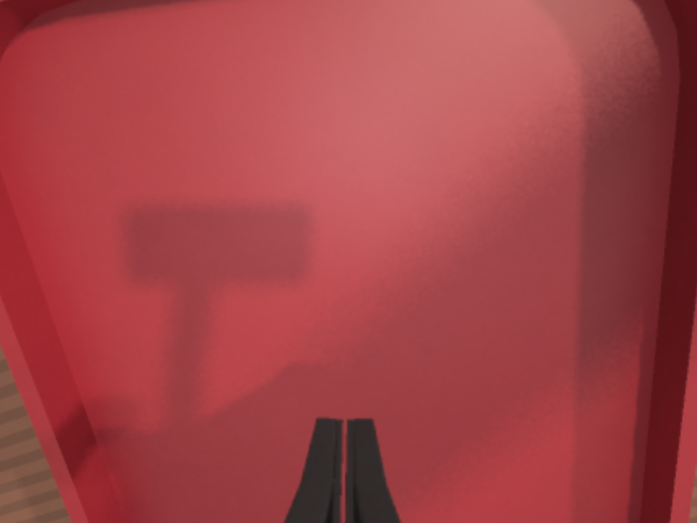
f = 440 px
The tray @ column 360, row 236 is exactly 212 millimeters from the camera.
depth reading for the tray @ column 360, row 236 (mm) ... 212
